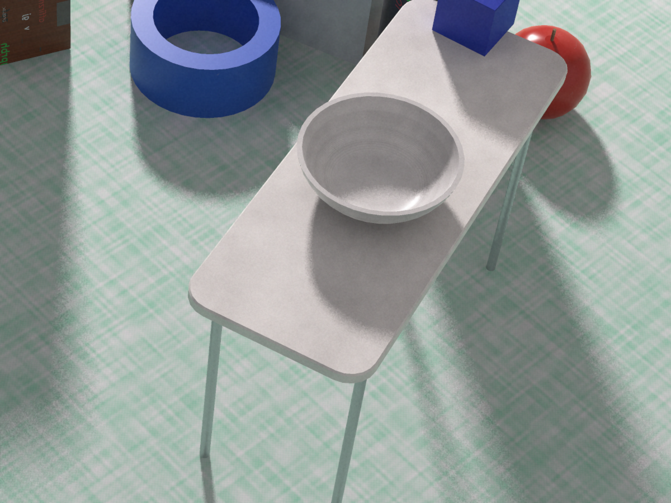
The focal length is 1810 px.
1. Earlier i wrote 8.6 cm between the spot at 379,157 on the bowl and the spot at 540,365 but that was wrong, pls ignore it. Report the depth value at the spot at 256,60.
127.4 cm
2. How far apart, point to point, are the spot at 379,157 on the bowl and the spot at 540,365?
22.3 cm
